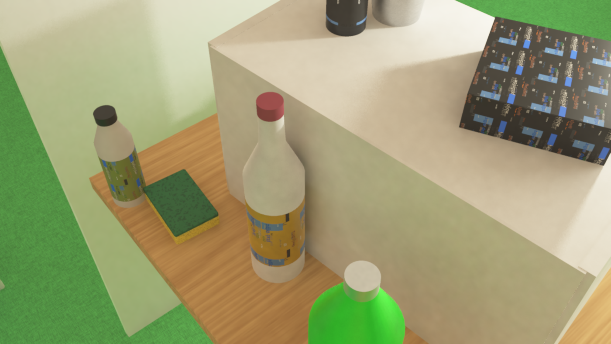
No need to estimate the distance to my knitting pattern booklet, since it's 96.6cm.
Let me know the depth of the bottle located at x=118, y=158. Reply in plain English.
About 87.4cm from the camera.
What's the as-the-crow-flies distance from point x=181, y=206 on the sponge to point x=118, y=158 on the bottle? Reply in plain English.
Around 11.6cm.
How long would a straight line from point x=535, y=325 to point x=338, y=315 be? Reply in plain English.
About 23.4cm, straight-line.
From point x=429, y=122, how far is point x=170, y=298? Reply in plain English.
Roughly 123.5cm in a straight line.
